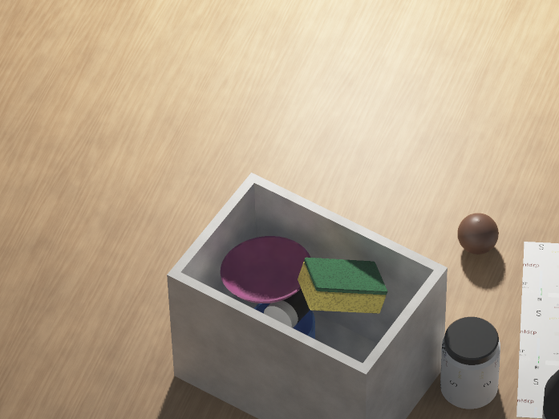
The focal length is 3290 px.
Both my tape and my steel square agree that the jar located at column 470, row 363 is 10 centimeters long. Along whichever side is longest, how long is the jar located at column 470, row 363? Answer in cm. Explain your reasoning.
Real size = 10.0 cm (from the question)
Answer: 10.0 cm
